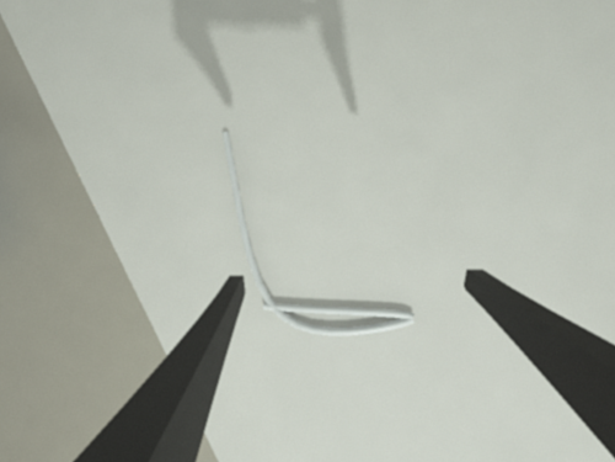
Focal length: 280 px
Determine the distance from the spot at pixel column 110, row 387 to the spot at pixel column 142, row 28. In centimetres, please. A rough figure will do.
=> approximately 128 centimetres
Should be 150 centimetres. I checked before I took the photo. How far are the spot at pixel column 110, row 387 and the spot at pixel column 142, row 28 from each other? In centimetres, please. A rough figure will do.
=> 150 centimetres
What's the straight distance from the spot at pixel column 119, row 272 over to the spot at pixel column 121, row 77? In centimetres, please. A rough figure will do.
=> approximately 127 centimetres
